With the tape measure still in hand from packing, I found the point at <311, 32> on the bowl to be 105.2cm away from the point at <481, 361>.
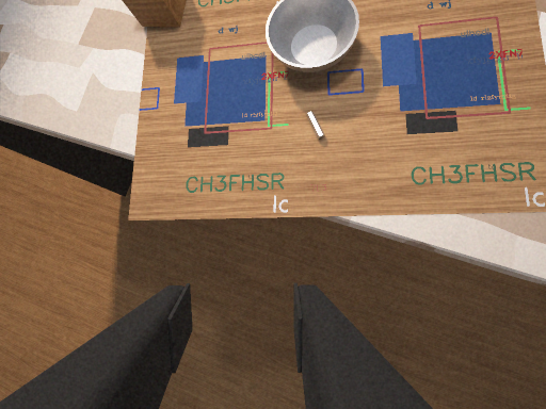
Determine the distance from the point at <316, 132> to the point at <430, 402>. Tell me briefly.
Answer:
I get 100.5cm.
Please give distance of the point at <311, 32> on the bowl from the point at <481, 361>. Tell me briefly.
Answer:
105.2cm
